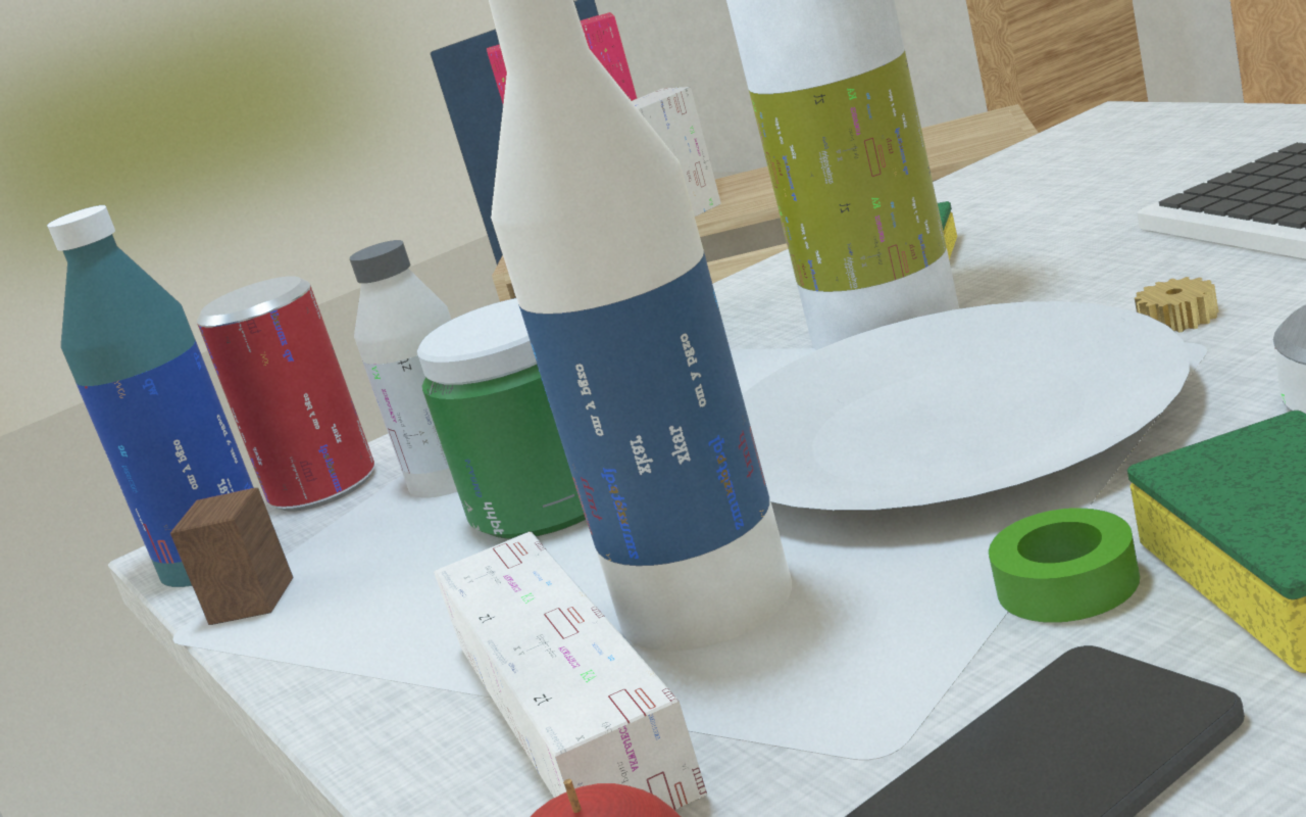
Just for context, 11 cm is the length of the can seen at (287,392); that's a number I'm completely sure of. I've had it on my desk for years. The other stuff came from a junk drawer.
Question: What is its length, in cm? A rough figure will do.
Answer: 11 cm.

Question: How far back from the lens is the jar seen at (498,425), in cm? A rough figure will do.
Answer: 65 cm.

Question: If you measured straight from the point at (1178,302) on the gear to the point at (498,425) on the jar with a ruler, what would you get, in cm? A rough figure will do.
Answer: 30 cm.

